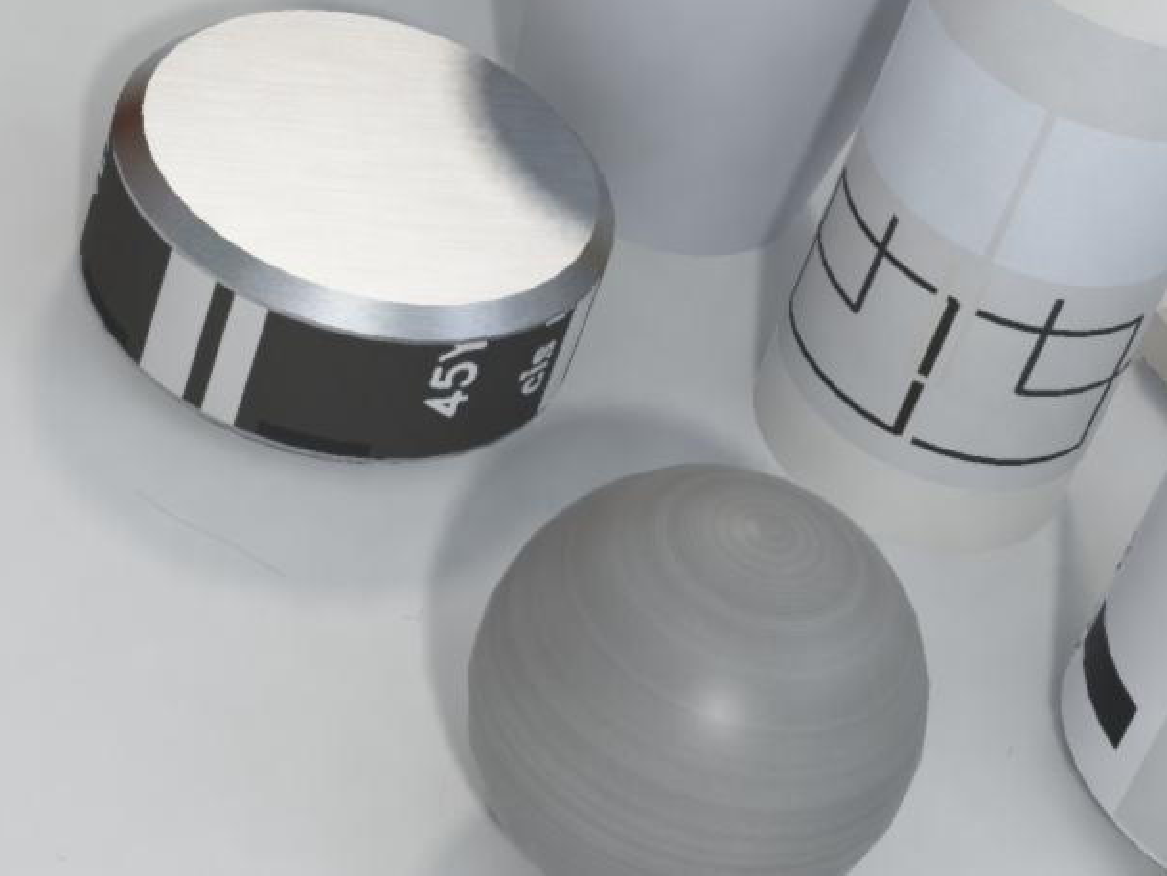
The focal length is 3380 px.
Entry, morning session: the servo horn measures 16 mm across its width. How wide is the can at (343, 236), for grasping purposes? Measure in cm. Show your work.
Depth ≈ 55.0 cm
Endpoints: (98, 173), (590, 303)
Span in pixels = √((590 − 98)² + (303 − 173)²) = 509 px
True span = depth × span in pixels / focal length = 55.0 × 509 / 3380 = 8.3 cm
